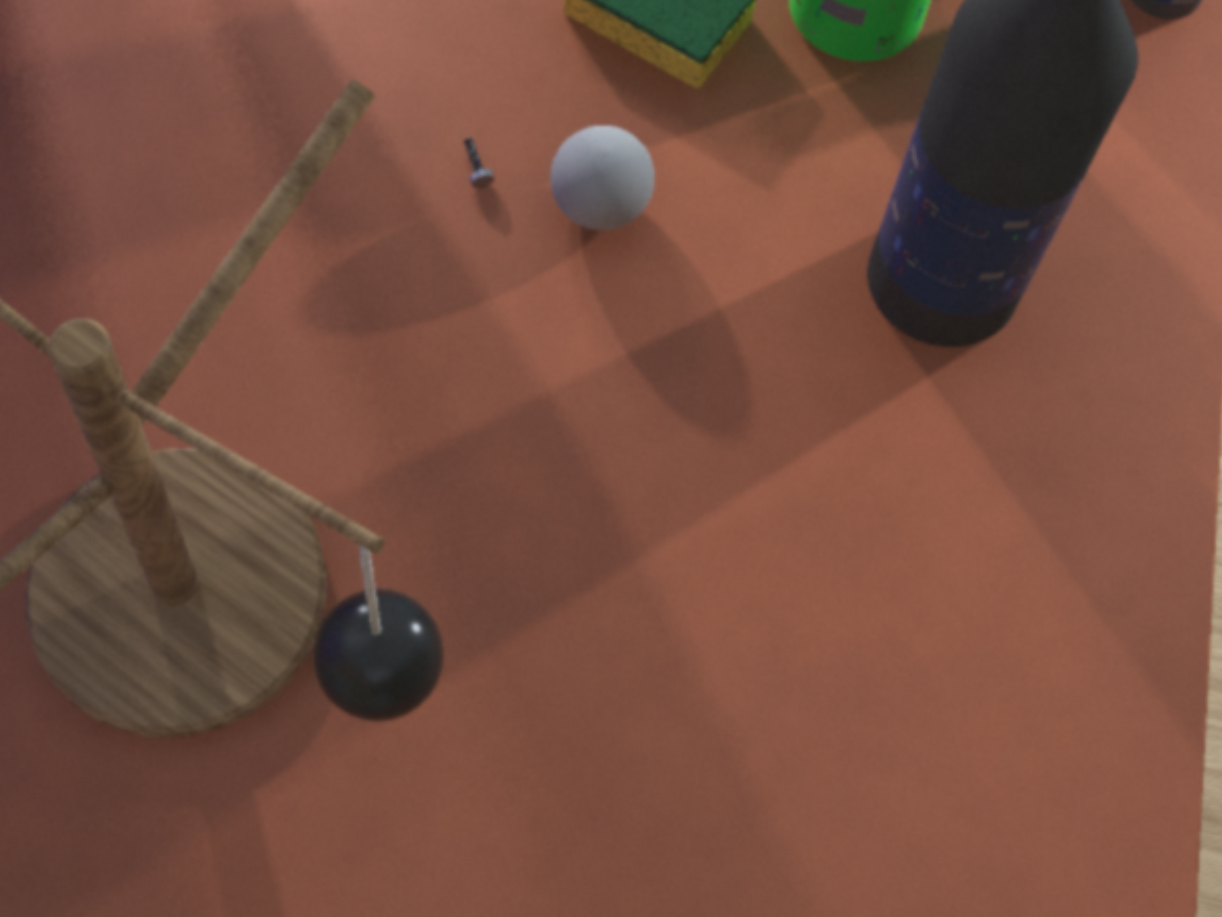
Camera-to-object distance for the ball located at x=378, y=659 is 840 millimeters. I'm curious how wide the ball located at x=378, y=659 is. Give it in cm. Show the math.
Depth = 84.0 cm, as given
Opposite edges: (331, 701), (423, 609)
Size in the image = √((423 − 331)² + (701 − 609)²) = 130 px
Focal length ≈ 1990 px
Physical size = depth × size in the image ÷ focal length = 84.0 × 130 ÷ 1990 = 5.5 cm
